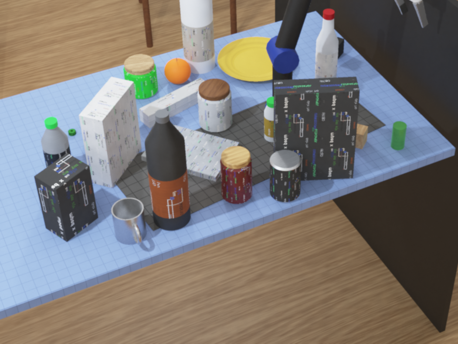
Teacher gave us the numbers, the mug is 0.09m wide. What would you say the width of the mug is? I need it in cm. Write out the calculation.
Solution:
True size ≈ 9.0 cm (your figure)
So the width is 9.0 cm.
